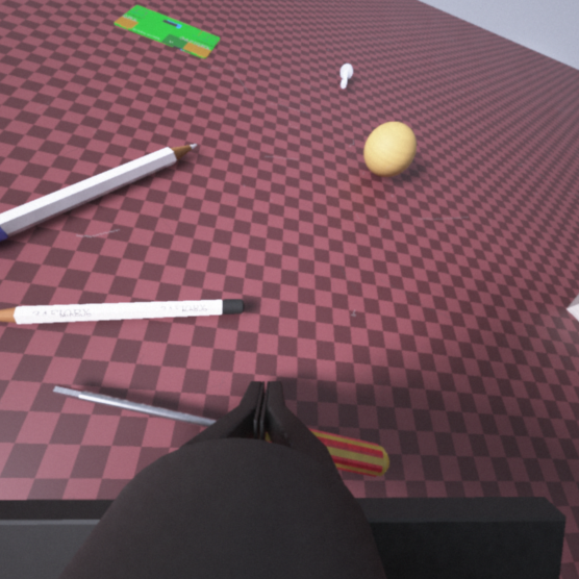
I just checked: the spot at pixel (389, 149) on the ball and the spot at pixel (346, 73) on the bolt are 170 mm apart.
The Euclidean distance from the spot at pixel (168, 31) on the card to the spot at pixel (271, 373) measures 351 mm.
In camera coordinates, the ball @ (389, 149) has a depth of 230 mm.
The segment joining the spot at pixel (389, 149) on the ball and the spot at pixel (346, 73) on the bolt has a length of 170 mm.
